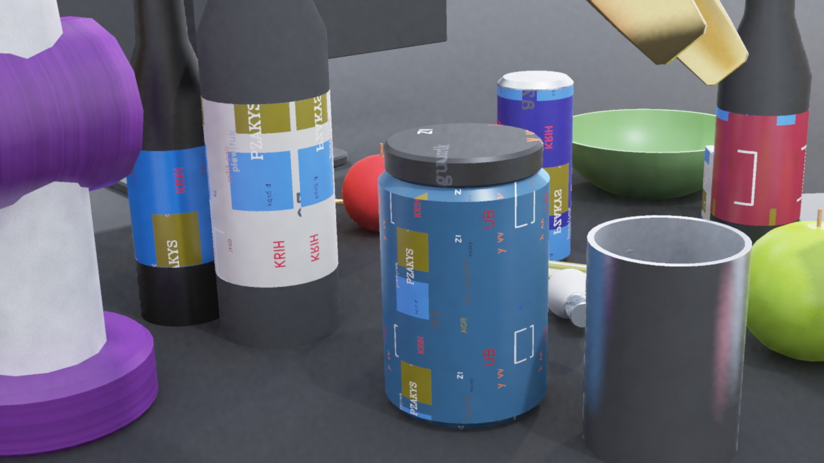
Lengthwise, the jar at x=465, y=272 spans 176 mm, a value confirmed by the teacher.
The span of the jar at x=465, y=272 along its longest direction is 176 mm.
